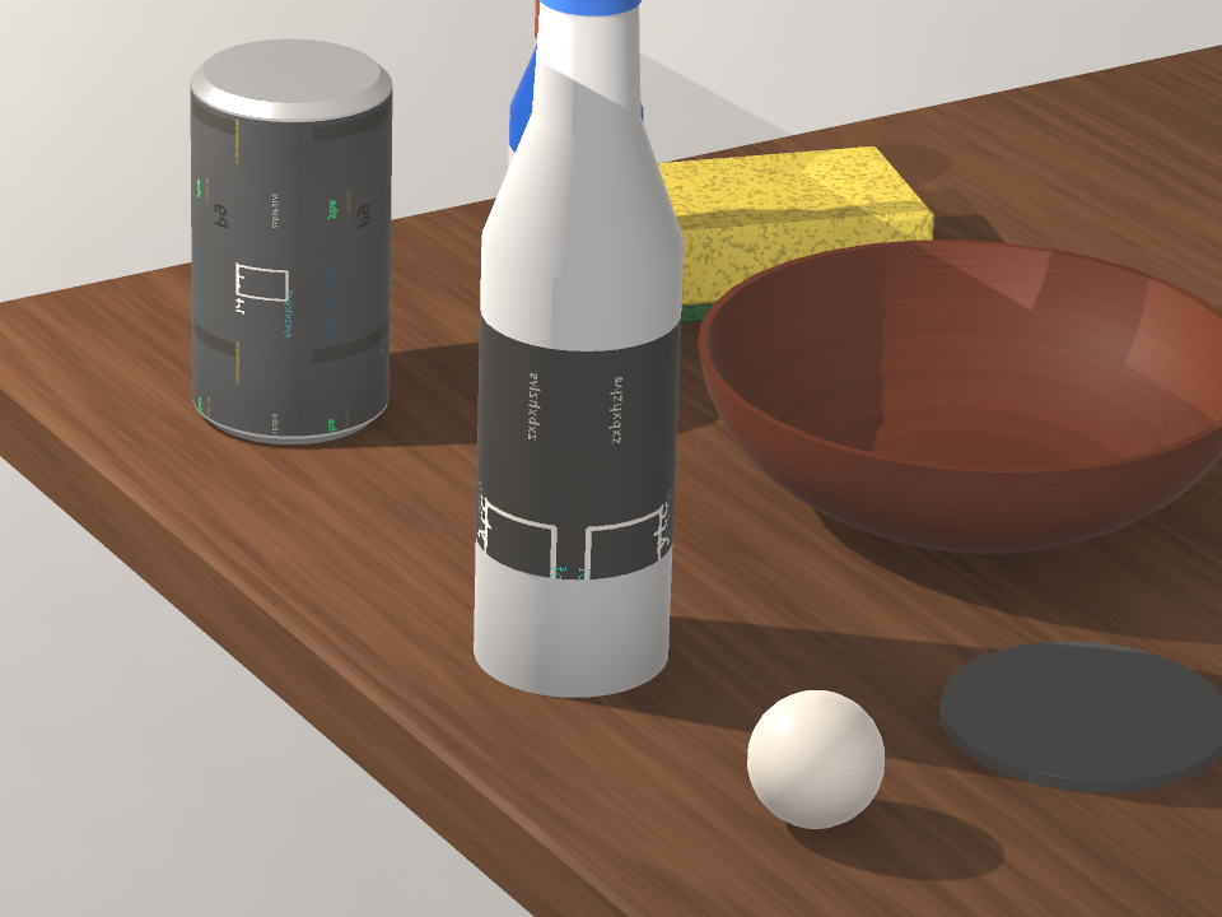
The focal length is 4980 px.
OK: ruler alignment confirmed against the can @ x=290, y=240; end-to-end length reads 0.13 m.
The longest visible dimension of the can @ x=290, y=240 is 0.13 m.
